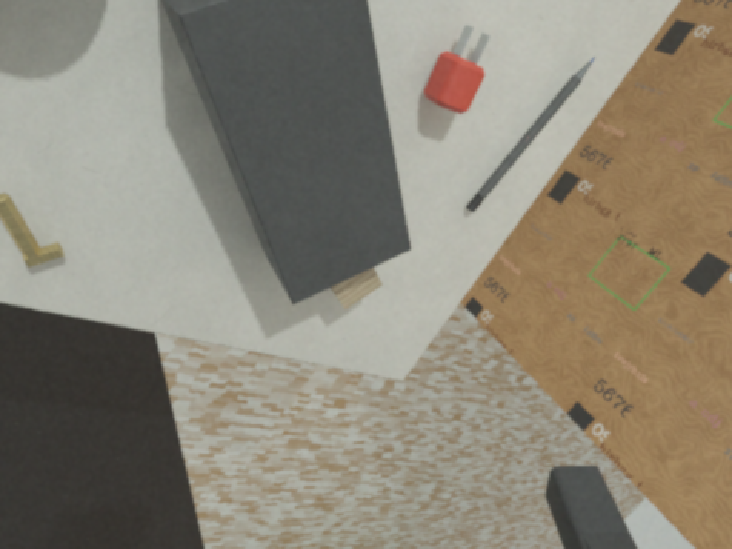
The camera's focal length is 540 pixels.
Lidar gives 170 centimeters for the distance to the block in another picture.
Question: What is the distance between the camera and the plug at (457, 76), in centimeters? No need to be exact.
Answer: 29

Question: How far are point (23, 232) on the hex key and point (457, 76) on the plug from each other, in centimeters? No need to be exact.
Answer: 23

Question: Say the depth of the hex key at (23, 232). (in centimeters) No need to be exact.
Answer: 26

